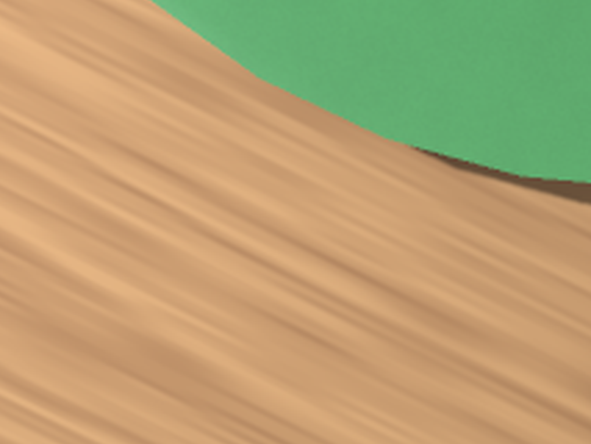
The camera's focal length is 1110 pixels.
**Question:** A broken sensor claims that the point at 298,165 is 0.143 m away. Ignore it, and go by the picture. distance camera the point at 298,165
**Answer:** 0.2 m

